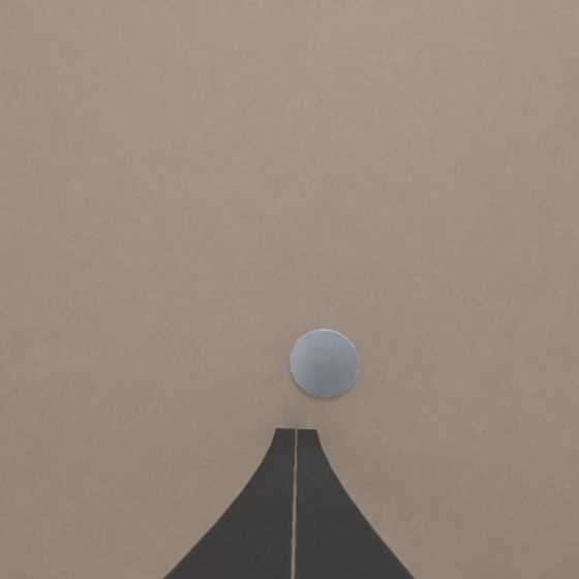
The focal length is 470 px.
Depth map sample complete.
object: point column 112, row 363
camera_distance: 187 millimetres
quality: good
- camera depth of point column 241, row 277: 177 millimetres
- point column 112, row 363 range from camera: 187 millimetres
